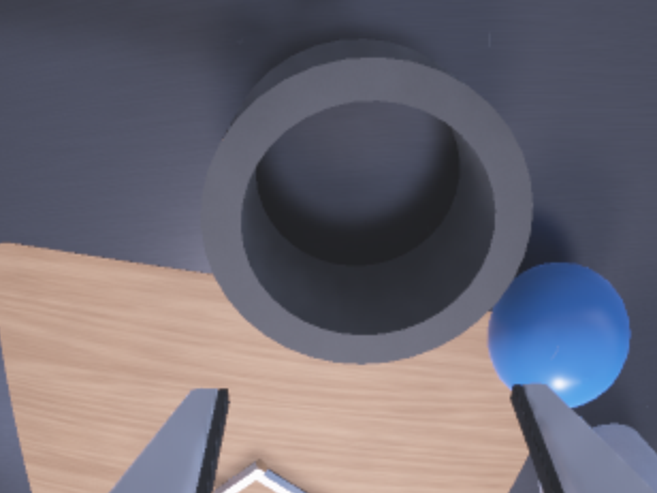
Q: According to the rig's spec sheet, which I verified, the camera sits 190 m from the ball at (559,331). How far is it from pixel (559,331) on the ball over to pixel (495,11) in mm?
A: 113 mm
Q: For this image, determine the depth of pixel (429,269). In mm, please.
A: 210 mm
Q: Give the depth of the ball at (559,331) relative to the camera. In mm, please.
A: 190 m can't be right. It looks like about 190 mm.
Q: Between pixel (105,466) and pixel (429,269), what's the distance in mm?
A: 202 mm
